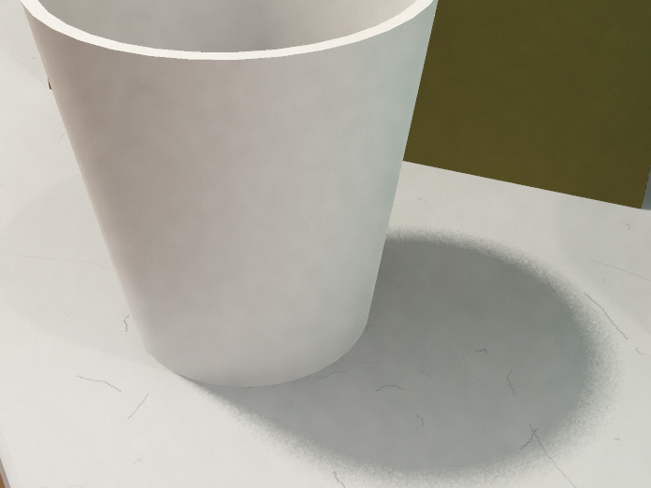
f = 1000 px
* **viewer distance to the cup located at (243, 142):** 187mm.
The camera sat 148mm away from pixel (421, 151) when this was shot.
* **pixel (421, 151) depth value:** 148mm.
